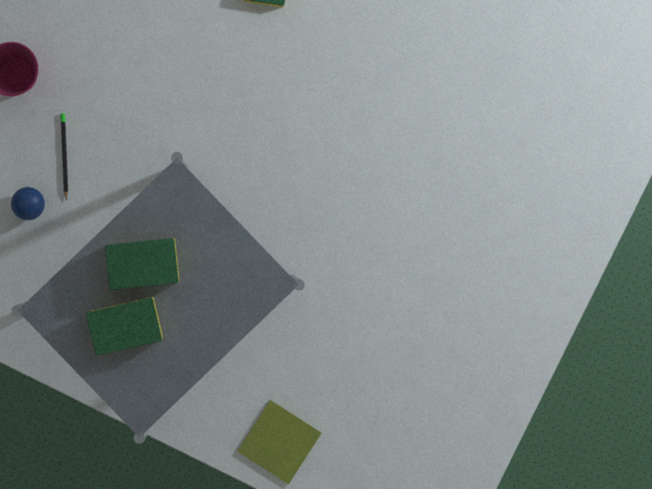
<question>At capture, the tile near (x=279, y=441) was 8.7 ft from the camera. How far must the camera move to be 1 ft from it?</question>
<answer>7.7 ft</answer>
